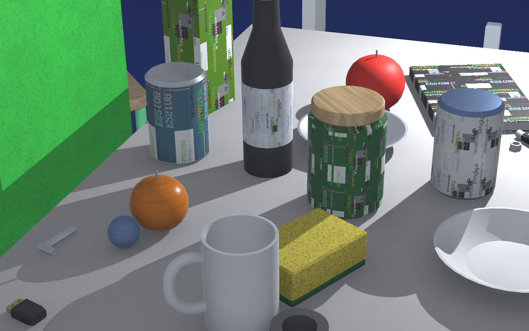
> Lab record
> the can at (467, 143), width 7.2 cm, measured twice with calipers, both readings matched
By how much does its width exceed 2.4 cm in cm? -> 4.8
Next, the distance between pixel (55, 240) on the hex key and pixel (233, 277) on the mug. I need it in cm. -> 26.2
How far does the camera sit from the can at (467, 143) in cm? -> 98.8
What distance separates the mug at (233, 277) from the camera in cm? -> 77.4
